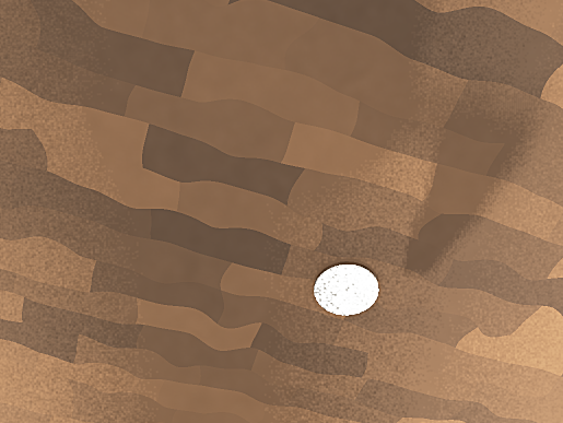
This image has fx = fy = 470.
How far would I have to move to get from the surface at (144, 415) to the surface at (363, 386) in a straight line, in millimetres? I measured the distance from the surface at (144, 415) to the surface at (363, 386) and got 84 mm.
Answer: 84 mm
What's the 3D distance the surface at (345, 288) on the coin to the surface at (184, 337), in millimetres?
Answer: 58 mm
